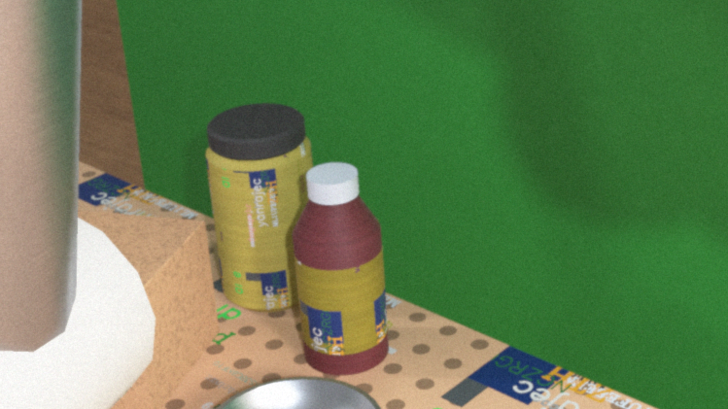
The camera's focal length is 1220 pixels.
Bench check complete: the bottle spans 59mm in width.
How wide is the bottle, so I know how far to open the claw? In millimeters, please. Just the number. 59
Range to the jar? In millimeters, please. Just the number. 877
